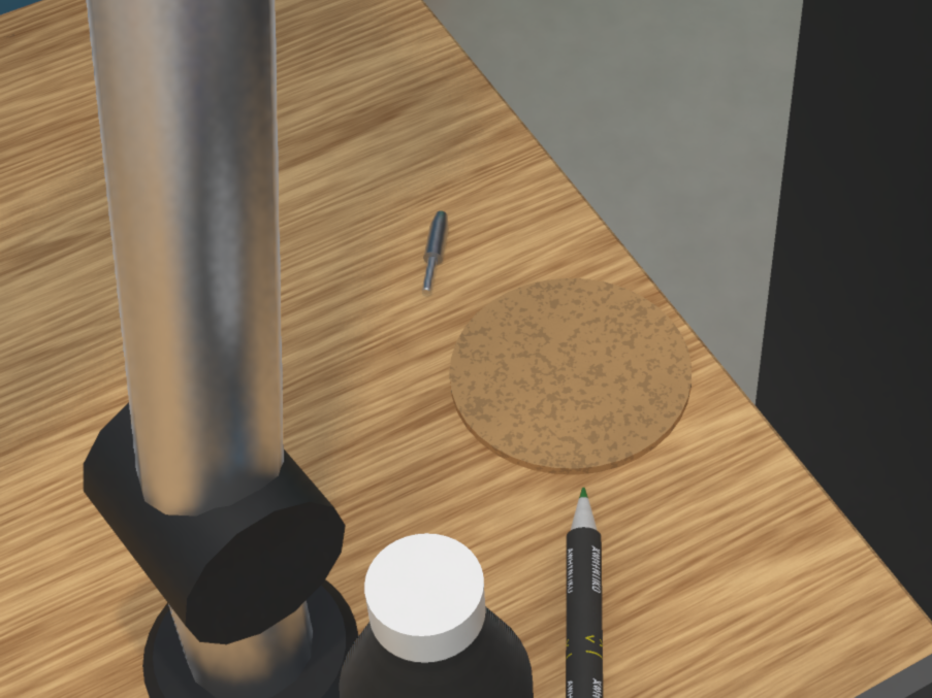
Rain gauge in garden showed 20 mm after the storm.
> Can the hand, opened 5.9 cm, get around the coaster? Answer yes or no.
no
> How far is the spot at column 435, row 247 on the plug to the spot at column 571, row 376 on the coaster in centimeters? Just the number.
8.4
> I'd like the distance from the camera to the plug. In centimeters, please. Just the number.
75.7
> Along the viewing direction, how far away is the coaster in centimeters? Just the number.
71.7
